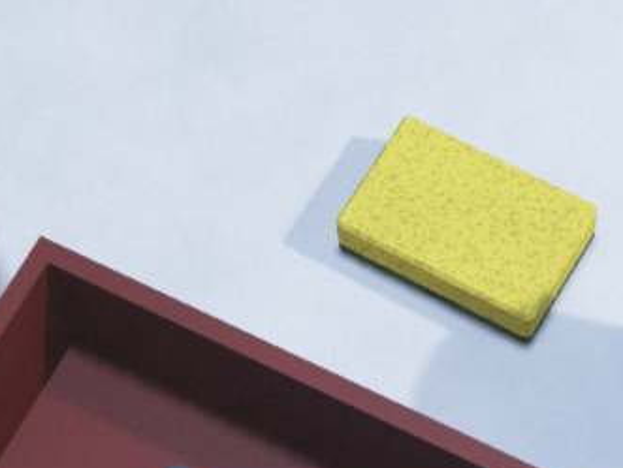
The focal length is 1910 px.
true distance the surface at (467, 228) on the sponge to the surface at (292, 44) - 14.5 cm
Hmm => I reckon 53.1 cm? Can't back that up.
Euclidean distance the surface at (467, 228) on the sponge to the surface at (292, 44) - 14.5 cm
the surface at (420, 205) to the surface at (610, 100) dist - 11.5 cm
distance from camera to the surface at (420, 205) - 85.1 cm
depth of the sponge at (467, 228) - 84.4 cm
